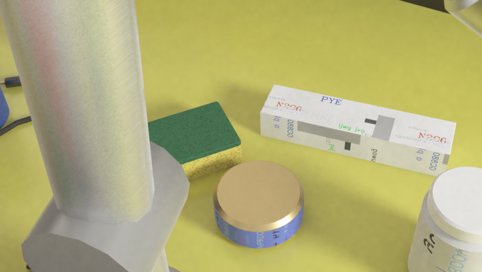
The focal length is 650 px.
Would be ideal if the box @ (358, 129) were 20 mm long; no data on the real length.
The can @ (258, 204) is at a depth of 594 mm.
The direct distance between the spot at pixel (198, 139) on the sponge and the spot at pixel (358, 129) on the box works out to 160 mm.
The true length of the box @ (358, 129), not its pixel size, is 192 mm.
